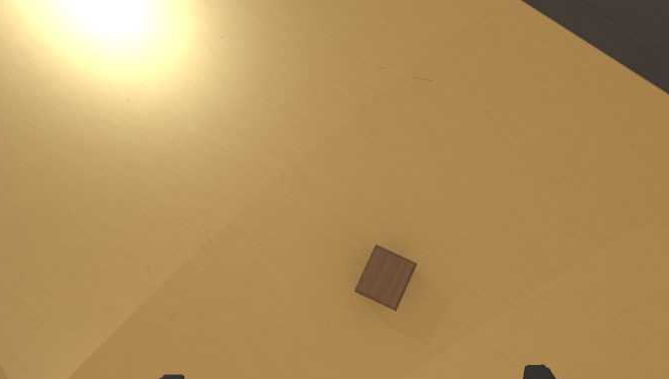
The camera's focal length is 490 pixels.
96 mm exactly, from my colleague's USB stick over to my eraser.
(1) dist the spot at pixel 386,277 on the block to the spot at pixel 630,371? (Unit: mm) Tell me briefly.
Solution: Somewhere around 139 mm.
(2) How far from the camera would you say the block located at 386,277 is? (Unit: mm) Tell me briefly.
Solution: 237 mm, roughly.
